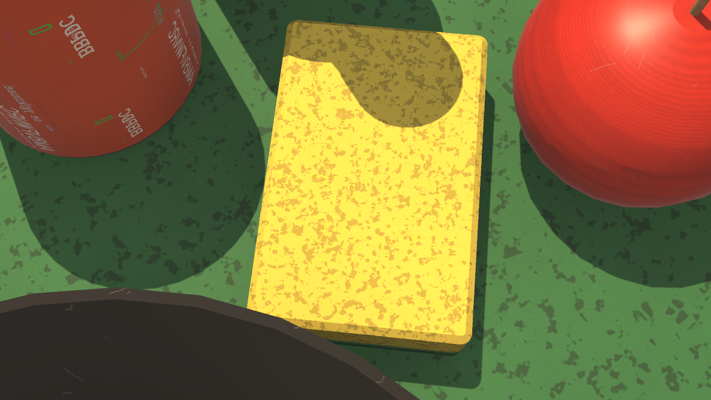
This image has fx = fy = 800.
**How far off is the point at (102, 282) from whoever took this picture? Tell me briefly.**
Depth: 245 mm.

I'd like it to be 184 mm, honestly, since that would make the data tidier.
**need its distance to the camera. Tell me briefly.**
Somewhere near 245 mm.

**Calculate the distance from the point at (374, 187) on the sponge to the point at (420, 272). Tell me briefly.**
Approximately 28 mm.

